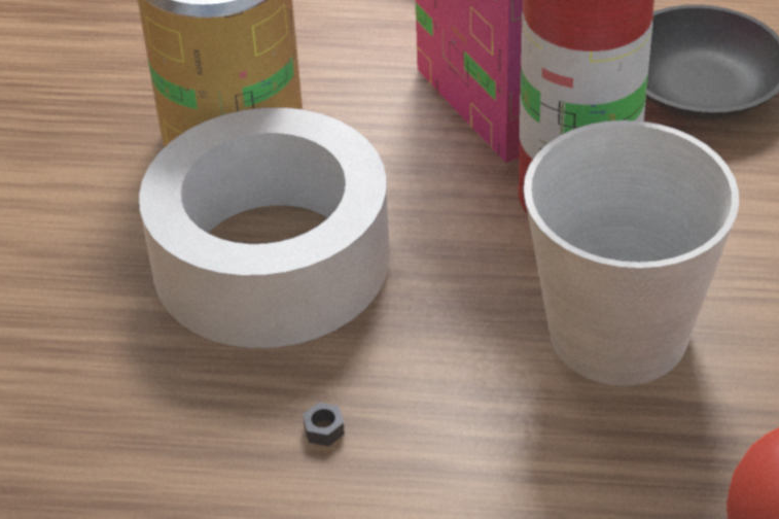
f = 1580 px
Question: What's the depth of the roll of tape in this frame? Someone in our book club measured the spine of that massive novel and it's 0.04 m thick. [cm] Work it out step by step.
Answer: True size ≈ 10.9 cm
Edges: (146, 243), (387, 212)
Apparent size = √((387 - 146)² + (243 - 212)²) = 243 px
Depth = focal length × true size / apparent size = 1580 × 10.9 / 243 = 70.9 cm
